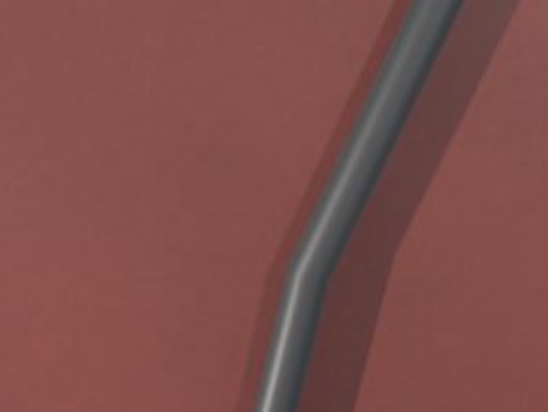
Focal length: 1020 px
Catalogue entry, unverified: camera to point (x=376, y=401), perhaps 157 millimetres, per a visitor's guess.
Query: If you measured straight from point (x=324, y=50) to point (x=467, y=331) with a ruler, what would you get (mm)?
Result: 28mm.
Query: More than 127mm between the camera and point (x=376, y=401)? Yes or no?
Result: No.
